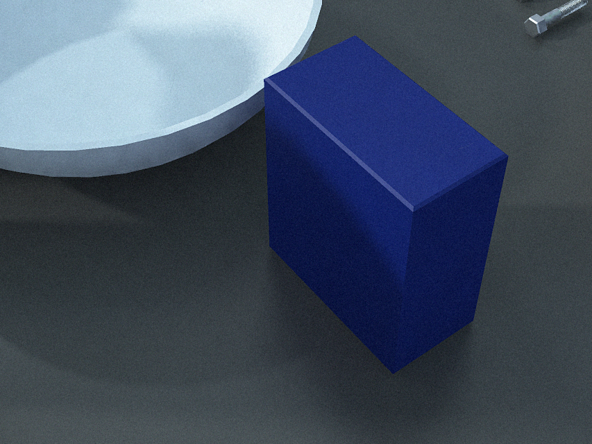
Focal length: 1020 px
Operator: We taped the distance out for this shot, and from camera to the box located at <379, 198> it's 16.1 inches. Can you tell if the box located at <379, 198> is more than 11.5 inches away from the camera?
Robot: yes
